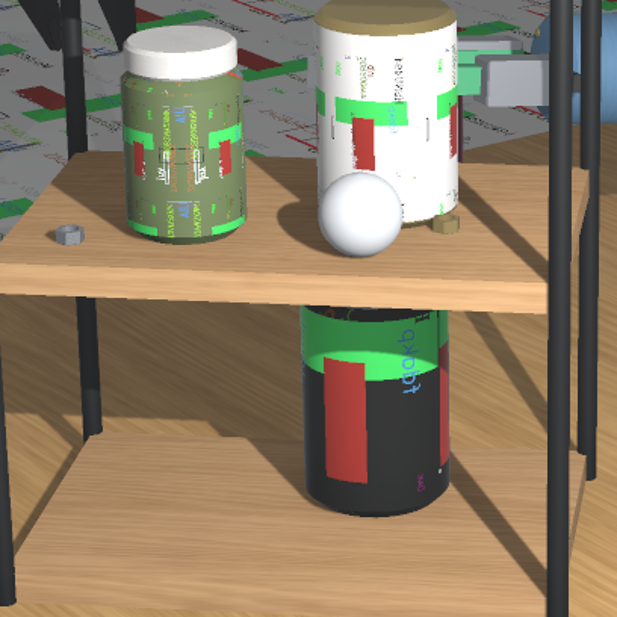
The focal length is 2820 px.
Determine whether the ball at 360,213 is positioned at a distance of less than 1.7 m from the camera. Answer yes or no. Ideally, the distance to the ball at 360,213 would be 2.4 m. Yes
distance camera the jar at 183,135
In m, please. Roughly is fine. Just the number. 1.4
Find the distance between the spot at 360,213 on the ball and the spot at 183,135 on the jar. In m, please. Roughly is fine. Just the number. 0.1
